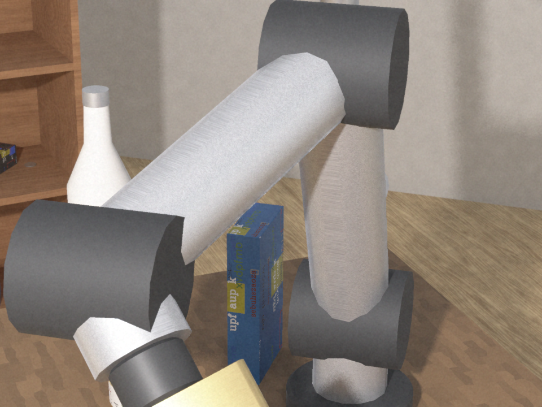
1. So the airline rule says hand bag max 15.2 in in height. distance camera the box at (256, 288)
The depth of the box at (256, 288) is 53.9 in.
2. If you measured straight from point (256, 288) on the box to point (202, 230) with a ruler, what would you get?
Point (256, 288) on the box and point (202, 230) are 16 in apart.
